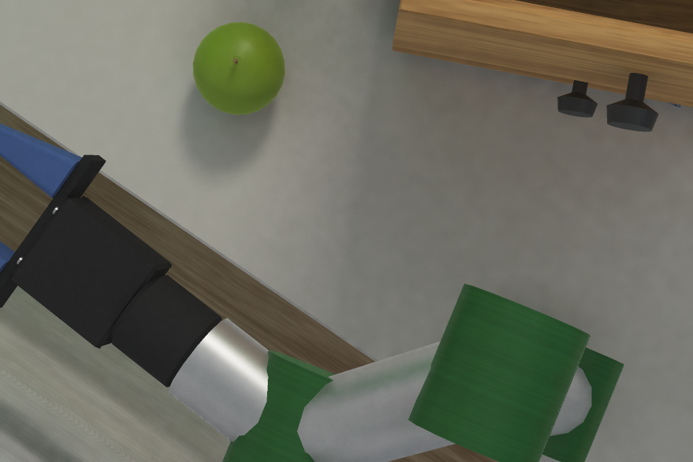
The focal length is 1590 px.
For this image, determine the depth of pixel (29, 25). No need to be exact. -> Roughly 115cm from the viewpoint.
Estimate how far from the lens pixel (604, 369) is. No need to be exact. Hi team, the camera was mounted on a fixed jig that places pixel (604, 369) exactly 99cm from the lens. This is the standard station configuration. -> No need to estimate: it's 99cm.
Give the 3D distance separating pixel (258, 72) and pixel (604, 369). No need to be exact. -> It comes to 32cm.
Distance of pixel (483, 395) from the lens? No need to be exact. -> The camera is 74cm from pixel (483, 395).
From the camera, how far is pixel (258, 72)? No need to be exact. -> The camera is 110cm from pixel (258, 72).
